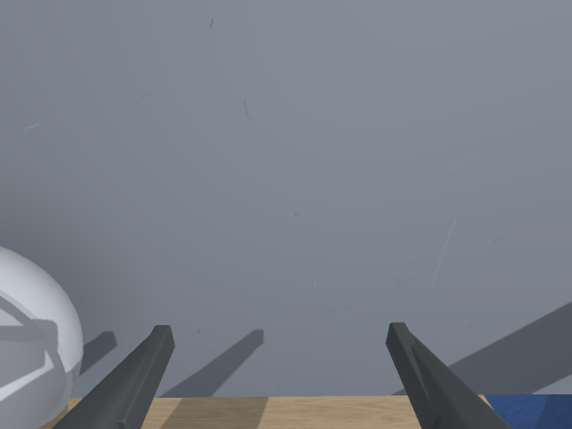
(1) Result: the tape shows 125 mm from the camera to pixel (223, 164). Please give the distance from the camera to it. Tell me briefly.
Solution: No need to estimate: it's 125 mm.
